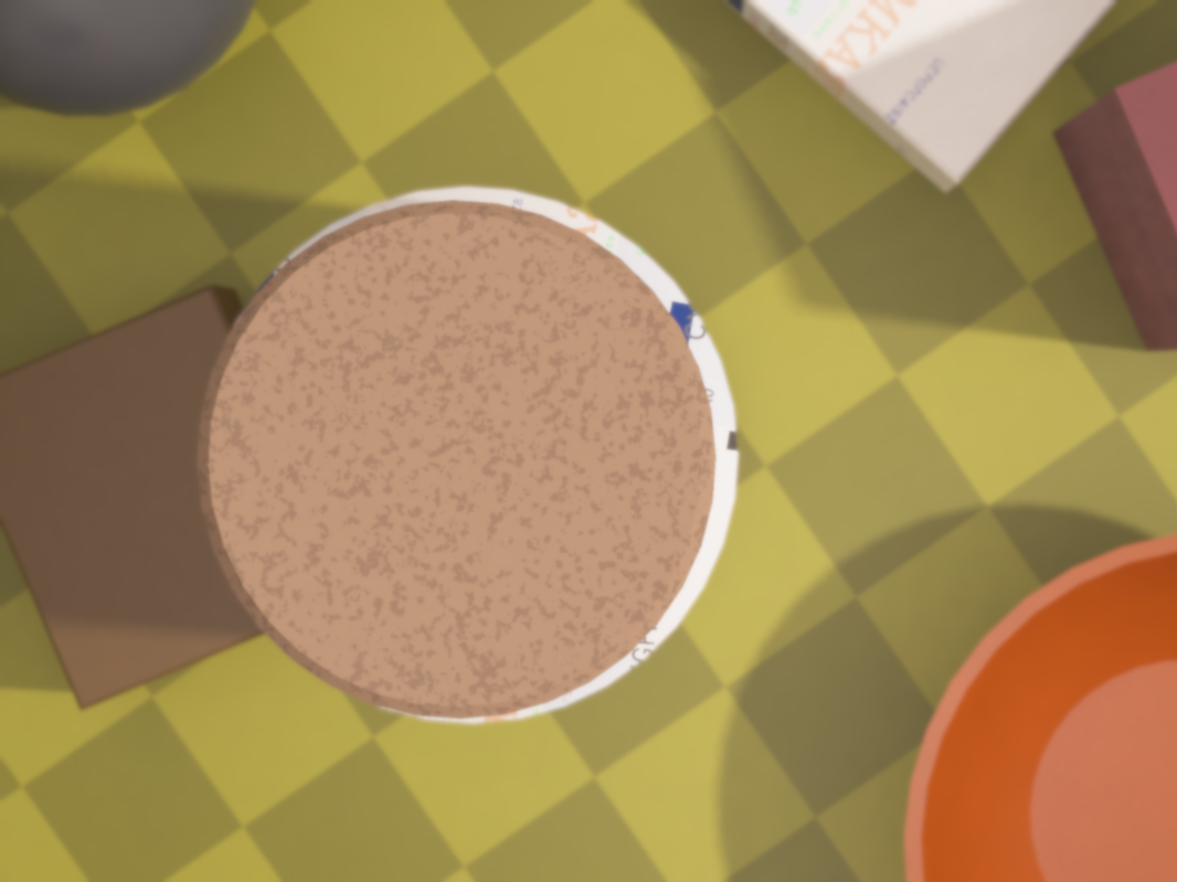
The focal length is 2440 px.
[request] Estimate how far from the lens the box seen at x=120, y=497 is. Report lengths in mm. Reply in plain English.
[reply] The box seen at x=120, y=497 is at a depth of 445 mm.
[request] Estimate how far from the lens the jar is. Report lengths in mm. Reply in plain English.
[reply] The camera is separated from the jar by 338 mm.
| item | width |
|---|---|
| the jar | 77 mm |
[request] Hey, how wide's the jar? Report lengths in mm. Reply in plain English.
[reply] The jar measures 77 mm across.
